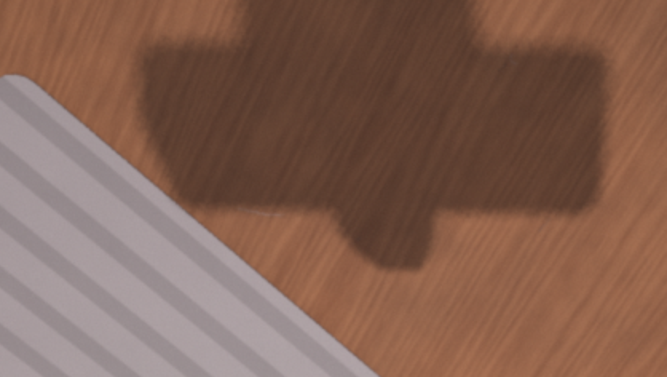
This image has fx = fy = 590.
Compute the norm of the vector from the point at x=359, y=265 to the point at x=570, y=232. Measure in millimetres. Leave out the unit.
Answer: 87
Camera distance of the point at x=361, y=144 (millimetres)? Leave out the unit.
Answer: 235
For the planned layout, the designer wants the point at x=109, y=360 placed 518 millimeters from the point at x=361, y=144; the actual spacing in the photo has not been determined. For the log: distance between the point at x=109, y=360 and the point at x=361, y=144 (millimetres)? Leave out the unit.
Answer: 144
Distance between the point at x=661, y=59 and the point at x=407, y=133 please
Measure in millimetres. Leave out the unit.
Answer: 99
